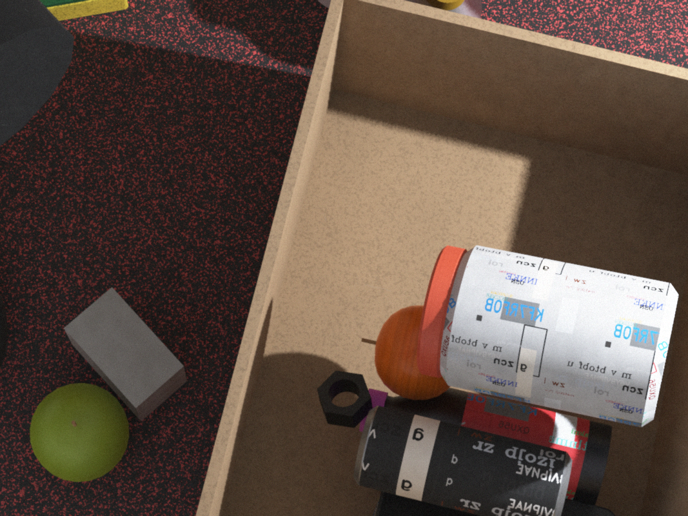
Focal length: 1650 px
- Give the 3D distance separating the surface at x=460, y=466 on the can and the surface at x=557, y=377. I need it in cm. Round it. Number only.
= 10
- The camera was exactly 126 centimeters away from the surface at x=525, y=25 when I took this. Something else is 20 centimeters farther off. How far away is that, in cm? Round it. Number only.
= 146
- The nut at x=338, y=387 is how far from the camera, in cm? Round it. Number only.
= 111
